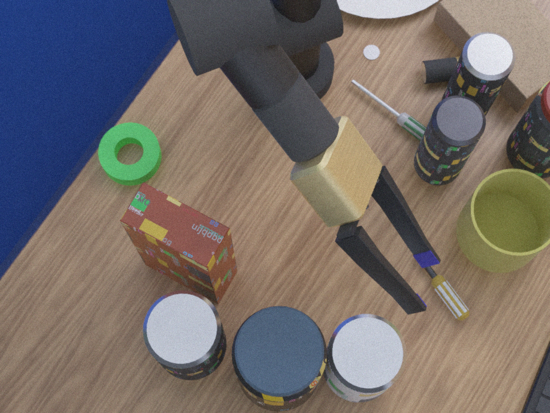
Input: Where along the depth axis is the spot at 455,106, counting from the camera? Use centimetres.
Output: approximately 93 cm
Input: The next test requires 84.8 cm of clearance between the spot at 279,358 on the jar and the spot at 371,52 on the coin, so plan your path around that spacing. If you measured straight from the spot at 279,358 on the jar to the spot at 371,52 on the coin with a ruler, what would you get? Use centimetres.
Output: approximately 40.8 cm
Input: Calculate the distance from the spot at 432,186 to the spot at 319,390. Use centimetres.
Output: approximately 25.6 cm
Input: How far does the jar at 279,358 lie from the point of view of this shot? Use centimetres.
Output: approximately 85.1 cm
